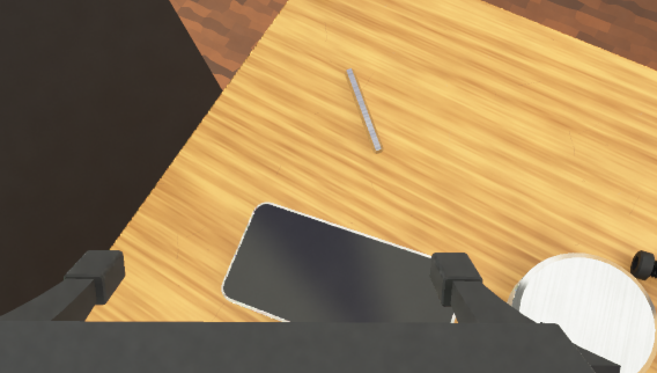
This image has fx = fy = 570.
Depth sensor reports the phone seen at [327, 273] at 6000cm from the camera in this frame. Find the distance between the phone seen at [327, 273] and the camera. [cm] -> Roughly 39.7cm. The 6000cm figure must have the wrong number or unit.
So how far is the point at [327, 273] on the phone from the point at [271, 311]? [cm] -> 4.7cm
